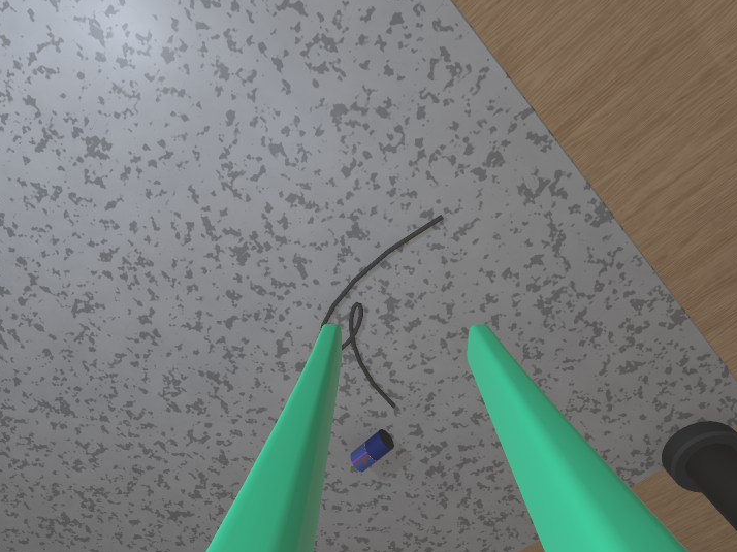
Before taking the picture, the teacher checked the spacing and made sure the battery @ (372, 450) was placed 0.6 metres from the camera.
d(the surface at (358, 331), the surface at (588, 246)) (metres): 0.33
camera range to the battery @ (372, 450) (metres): 0.6
